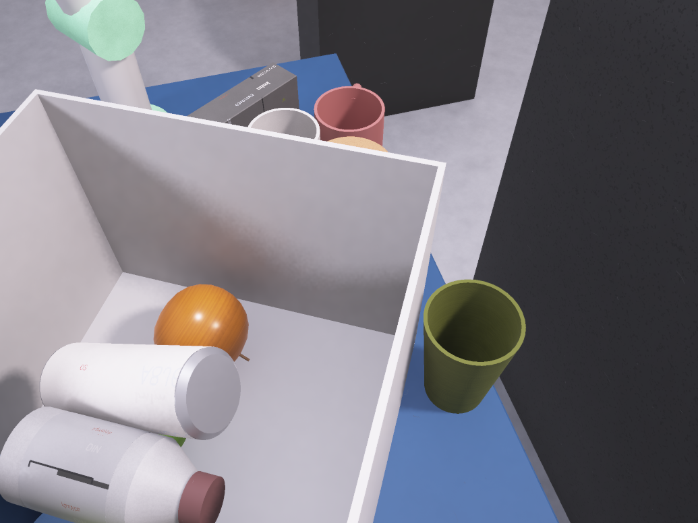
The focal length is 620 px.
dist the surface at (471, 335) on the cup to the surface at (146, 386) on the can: 28.1 cm.
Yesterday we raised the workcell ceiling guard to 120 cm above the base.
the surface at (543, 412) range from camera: 123.1 cm.
